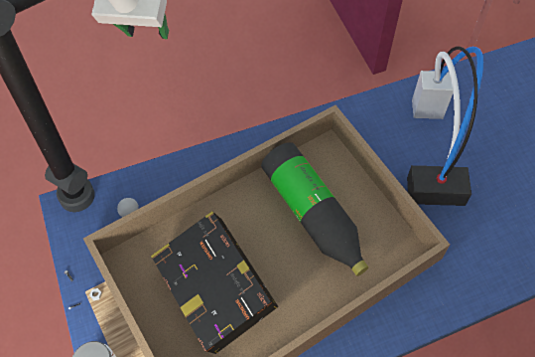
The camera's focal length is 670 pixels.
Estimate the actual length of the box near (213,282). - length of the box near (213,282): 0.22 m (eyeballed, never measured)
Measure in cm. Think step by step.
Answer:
Depth ≈ 127.4 cm
Opposite edges: (180, 234), (243, 331)
Span in pixels = sqrt((243 - 180)^2 + (331 - 234)^2) = 116 px
True span = depth * span in pixels / focal length = 127.4 * 116 / 670 = 22.1 cm
